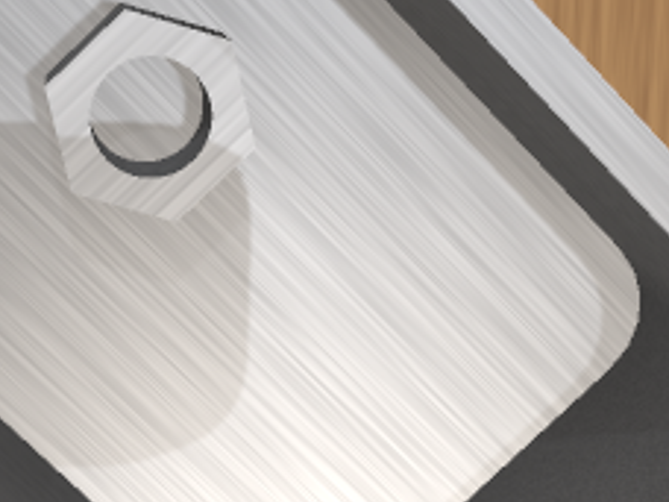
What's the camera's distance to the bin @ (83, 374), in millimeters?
292 millimeters
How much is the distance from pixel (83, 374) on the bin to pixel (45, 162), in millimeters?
40 millimeters
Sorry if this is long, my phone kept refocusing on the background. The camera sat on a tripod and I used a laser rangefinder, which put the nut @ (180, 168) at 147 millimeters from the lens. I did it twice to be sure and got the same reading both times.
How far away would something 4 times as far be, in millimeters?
588 millimeters
